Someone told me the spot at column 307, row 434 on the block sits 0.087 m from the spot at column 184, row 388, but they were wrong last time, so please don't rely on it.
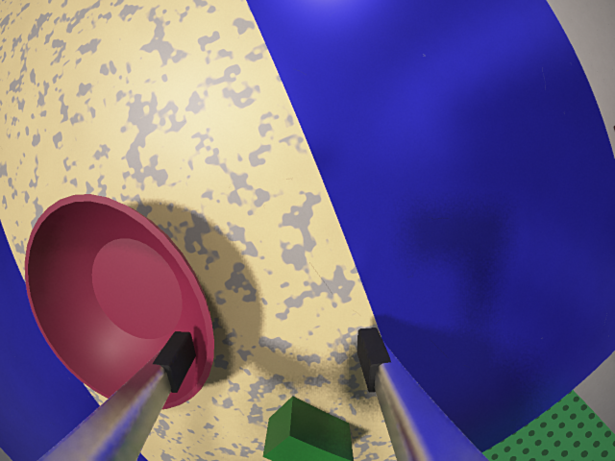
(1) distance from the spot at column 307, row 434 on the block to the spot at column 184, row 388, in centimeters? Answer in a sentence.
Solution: Measured point to point, the spot at column 307, row 434 on the block and the spot at column 184, row 388 are 6.8 centimetres apart.
